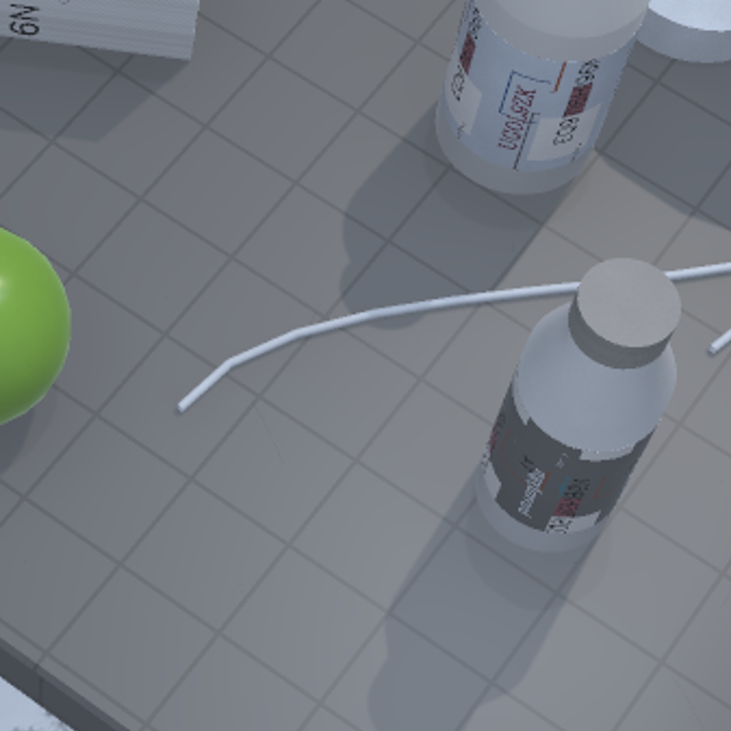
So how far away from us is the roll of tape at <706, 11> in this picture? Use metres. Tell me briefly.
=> Depth: 0.862 metres.
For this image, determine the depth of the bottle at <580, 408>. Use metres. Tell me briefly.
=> It's about 0.702 metres away.
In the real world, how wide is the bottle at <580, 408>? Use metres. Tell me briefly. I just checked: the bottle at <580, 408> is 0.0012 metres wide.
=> I think there's been a mix-up: it looks like 0.044 metres, not 0.0012 metres.
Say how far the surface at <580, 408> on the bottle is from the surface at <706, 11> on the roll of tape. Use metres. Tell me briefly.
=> Close to 0.232 metres.
